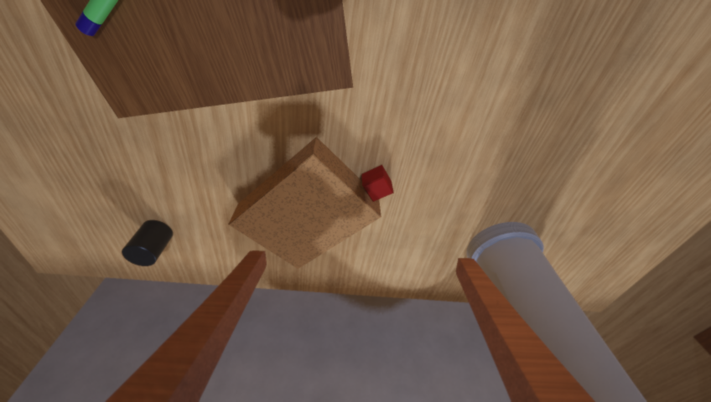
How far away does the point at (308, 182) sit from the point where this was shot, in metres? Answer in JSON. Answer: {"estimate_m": 0.279}
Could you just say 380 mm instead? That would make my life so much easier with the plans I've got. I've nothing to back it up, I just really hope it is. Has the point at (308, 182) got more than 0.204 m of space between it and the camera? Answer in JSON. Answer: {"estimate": true}
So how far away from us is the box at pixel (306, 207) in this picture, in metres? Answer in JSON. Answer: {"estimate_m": 0.298}
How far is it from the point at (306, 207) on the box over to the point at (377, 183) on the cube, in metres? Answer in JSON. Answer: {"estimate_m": 0.076}
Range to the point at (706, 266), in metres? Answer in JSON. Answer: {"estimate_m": 1.712}
